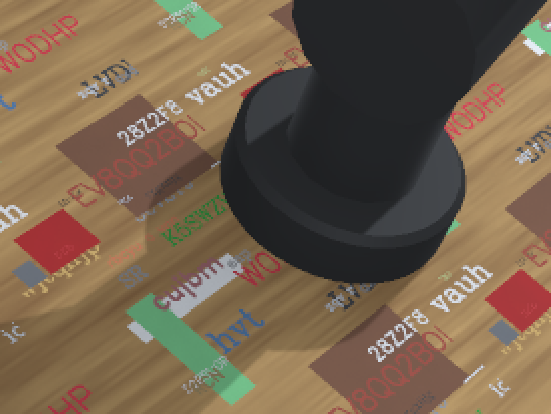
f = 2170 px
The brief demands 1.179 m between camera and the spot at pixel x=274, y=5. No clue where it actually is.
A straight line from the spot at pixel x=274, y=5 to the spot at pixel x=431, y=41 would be 0.239 m long.
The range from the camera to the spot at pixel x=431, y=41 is 0.91 m.
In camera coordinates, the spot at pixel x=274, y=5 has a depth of 1.136 m.
